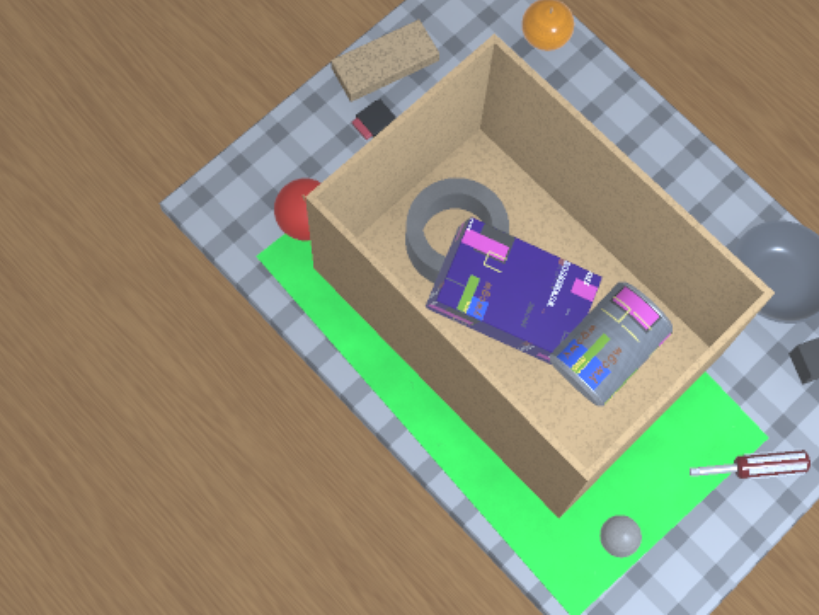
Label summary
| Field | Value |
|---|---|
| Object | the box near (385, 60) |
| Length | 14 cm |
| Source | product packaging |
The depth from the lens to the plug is 199 cm.
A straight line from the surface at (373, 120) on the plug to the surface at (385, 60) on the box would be 9 cm long.
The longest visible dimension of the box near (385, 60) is 14 cm.
